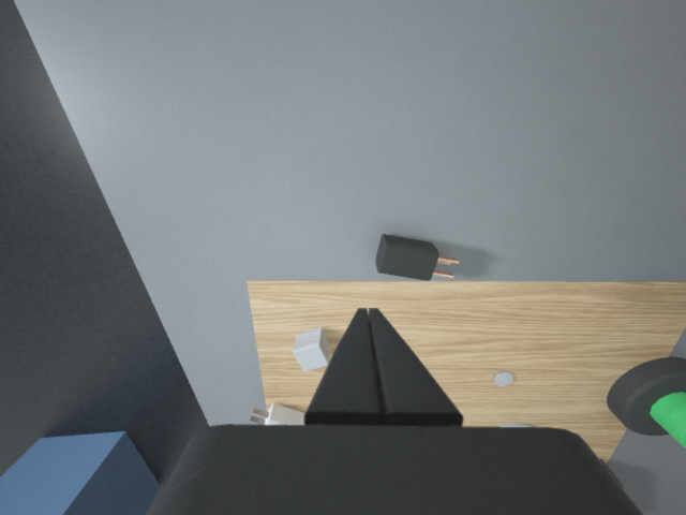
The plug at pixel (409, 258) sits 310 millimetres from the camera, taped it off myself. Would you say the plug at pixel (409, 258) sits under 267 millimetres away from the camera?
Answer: No.
